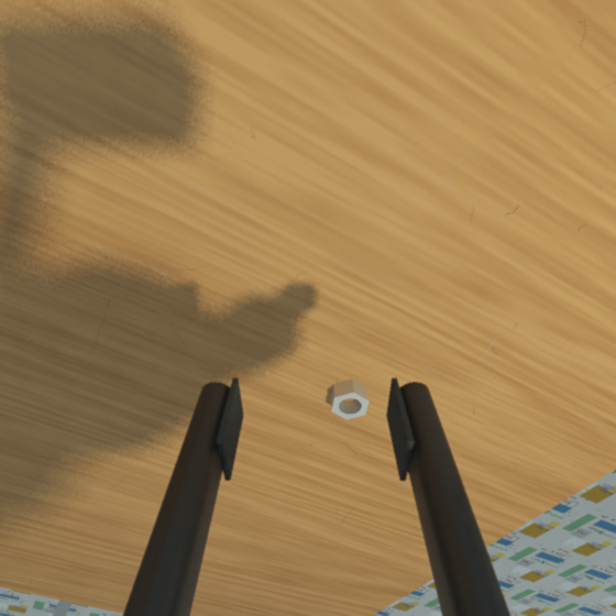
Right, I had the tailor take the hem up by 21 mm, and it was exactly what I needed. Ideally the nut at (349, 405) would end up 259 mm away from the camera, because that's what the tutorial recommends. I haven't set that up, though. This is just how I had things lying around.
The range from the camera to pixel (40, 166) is 153 mm.
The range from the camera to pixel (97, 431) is 243 mm.
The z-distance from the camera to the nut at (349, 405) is 218 mm.
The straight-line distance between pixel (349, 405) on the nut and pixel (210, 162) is 147 mm.
